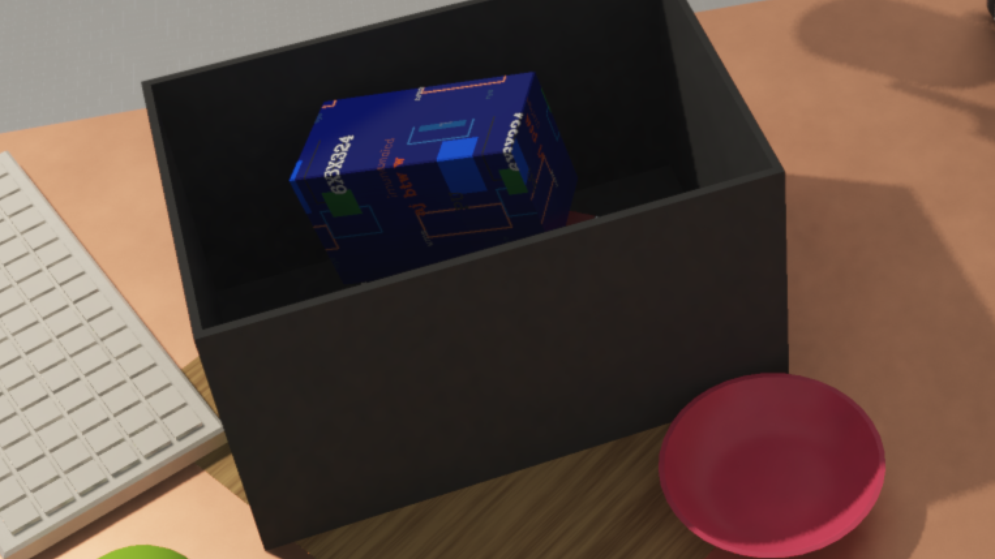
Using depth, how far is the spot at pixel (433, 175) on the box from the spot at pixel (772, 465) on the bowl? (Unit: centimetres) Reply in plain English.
It comes to 24.3 centimetres.
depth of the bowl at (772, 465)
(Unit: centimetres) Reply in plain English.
Around 101.7 centimetres.
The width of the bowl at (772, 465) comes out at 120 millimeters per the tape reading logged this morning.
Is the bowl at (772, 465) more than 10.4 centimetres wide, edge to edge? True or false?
true
